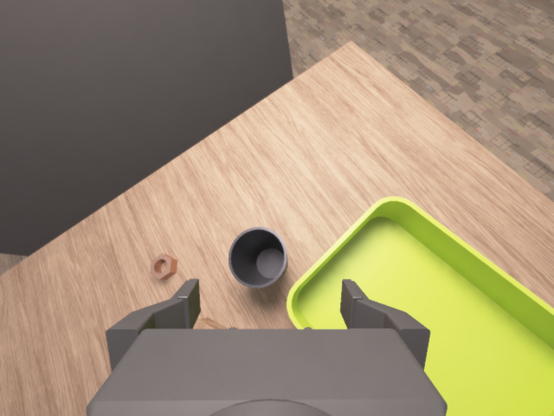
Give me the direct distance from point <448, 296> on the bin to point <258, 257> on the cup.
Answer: Straight line: 24cm.
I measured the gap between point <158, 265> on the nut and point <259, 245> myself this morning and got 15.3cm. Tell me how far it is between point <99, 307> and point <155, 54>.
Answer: I get 47.3cm.
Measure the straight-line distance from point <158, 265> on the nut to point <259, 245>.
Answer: Straight line: 15.3cm.
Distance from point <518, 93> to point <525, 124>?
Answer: I get 18.2cm.
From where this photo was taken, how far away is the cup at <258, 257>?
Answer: The depth is 32.2cm.
